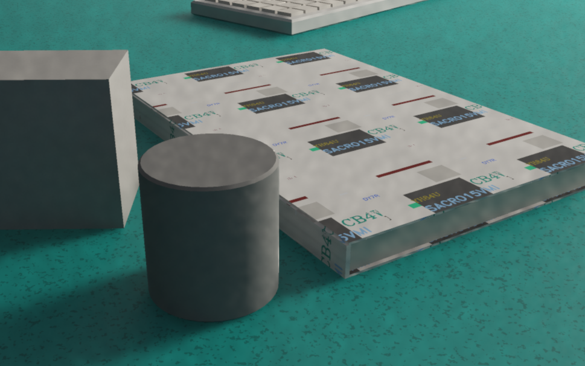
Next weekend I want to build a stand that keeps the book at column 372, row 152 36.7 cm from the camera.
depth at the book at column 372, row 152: 32.6 cm
